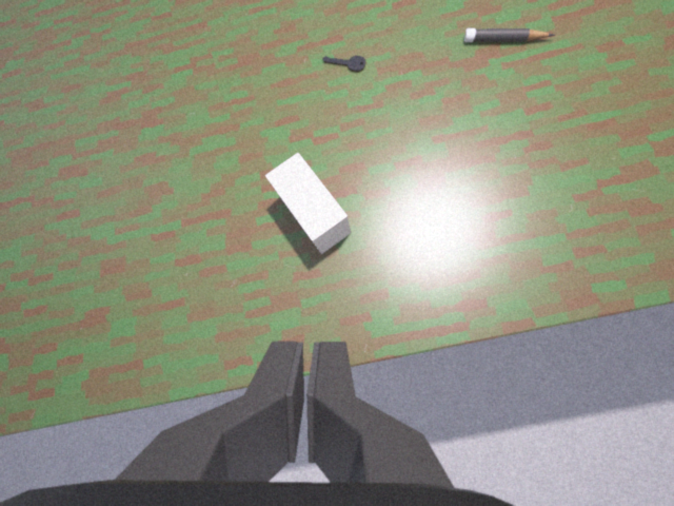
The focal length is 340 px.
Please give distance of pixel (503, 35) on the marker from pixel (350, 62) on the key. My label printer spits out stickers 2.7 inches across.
about 6.6 inches
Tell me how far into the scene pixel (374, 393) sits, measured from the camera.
about 38.3 inches
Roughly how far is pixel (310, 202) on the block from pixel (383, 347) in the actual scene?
about 5.8 inches
